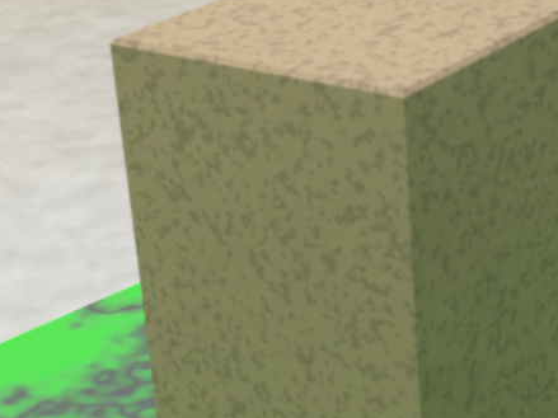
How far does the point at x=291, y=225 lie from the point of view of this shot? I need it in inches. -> The distance between the lens and the point at x=291, y=225 is 8.9in.
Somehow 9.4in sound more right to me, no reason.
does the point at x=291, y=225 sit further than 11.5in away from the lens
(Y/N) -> N
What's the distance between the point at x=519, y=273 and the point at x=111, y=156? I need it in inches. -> Straight-line distance, the point at x=519, y=273 to the point at x=111, y=156: 80.5in.
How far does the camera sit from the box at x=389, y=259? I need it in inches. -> The distance between the lens and the box at x=389, y=259 is 8.5in.
